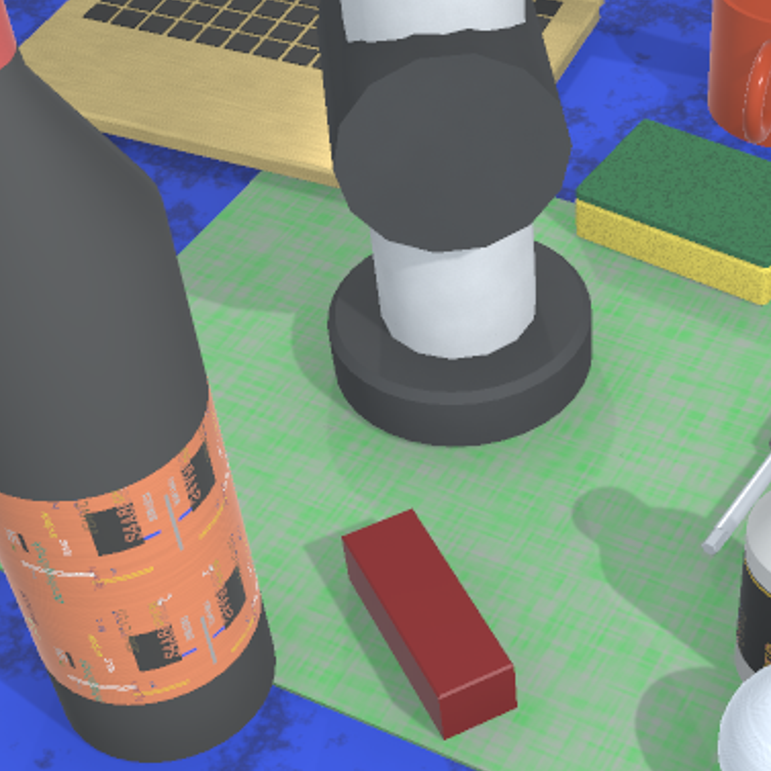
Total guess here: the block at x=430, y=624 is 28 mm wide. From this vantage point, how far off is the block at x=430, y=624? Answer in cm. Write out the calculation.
True size ≈ 3.8 cm
Edges: (388, 646), (469, 598)
Size in pixels = √((469 - 388)² + (646 - 598)²) = 94 px
Focal length ≈ 1680 px
Distance from the camera = focal length · true size / size in pixels = 1680 · 3.8 / 94 = 67.9 cm
